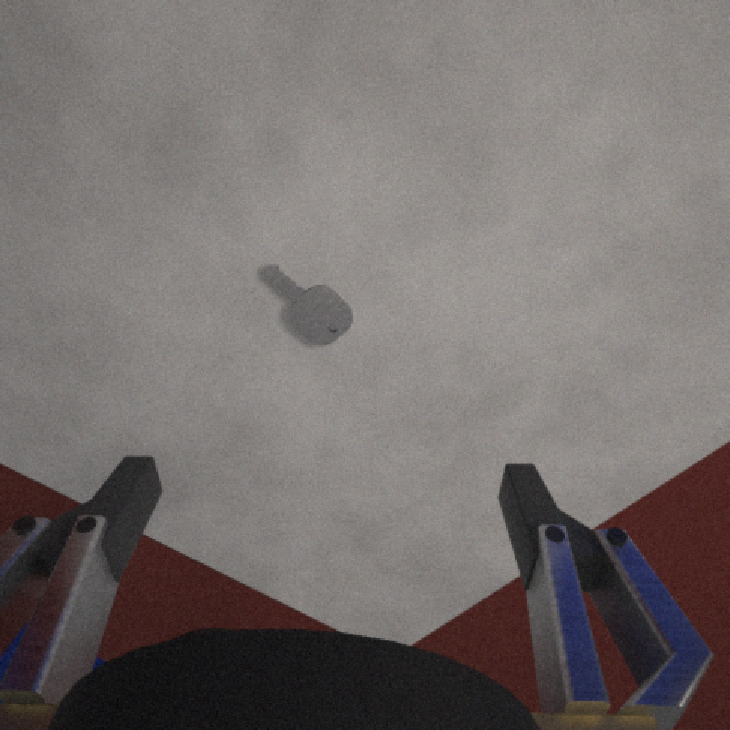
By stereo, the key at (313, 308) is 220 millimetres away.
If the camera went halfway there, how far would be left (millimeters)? 110 millimetres
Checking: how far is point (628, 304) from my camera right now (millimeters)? around 215 millimetres
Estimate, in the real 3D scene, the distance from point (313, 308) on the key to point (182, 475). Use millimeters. around 133 millimetres
